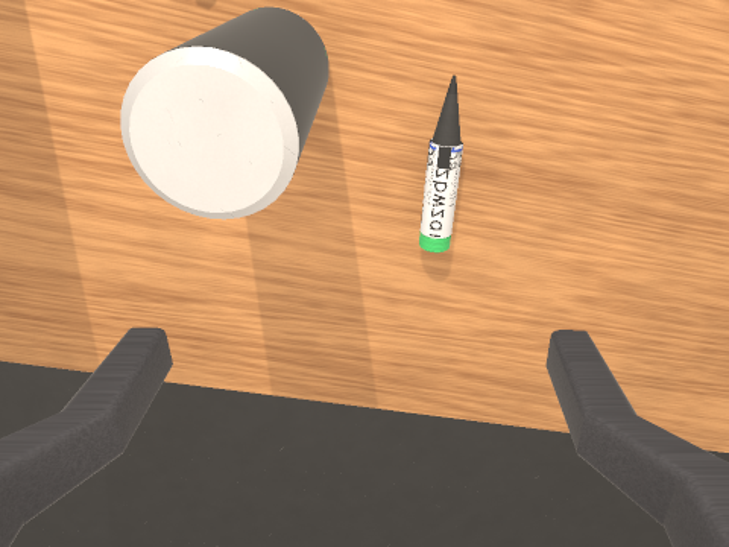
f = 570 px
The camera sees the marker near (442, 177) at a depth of 29.9 cm.
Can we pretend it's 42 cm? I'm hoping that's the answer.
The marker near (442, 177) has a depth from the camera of 29.9 cm.
